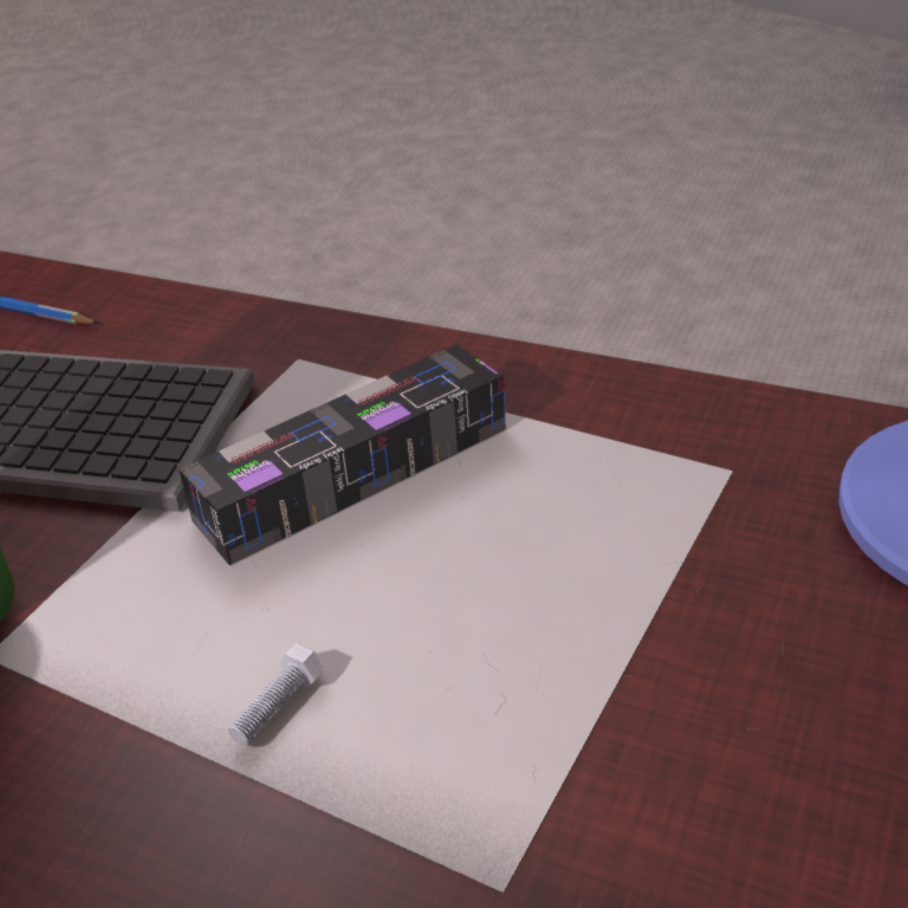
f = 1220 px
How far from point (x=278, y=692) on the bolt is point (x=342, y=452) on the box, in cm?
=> 15.2 centimetres
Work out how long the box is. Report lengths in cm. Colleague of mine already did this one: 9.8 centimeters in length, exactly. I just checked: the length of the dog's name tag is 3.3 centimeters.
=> 9.8 centimetres
